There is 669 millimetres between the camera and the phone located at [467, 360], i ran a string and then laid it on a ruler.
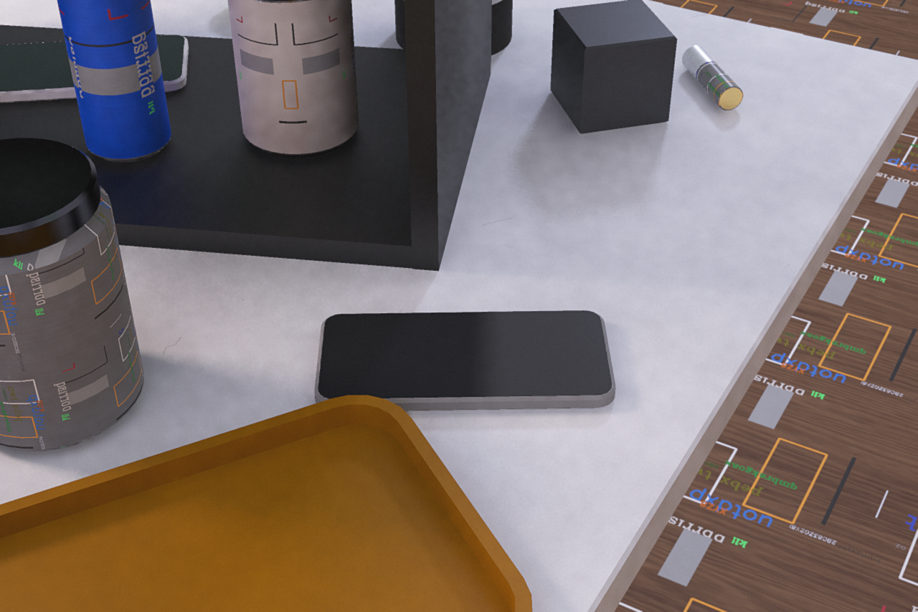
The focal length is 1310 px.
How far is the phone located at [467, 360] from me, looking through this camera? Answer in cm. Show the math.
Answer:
Distance = 66.9 cm, as given
No estimate is needed, so the answer is 66.9 cm.
